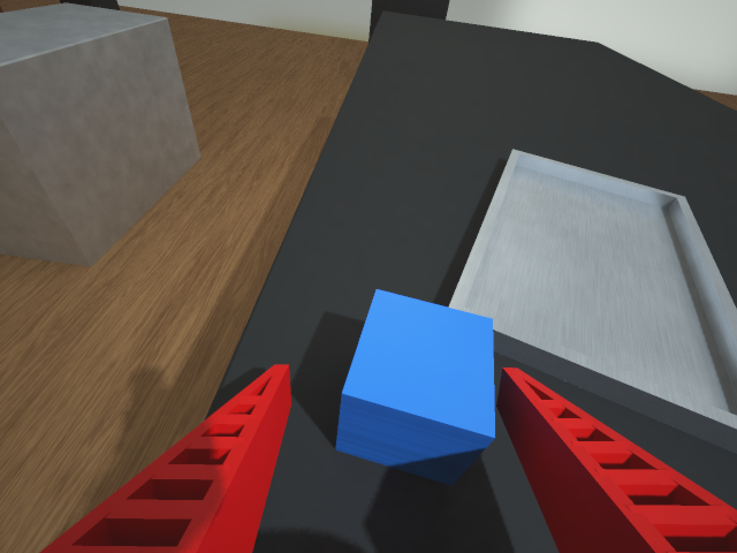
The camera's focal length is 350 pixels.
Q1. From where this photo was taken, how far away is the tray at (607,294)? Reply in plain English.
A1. Its depth is about 0.194 meters.

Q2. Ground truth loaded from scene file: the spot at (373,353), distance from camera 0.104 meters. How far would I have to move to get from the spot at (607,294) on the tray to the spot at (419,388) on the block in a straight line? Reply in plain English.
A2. I get 0.156 meters.

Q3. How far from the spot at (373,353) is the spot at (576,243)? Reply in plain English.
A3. 0.188 meters

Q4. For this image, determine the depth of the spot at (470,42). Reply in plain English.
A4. It's 0.749 meters away.

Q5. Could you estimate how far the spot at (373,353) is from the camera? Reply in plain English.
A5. 0.104 meters from the camera.

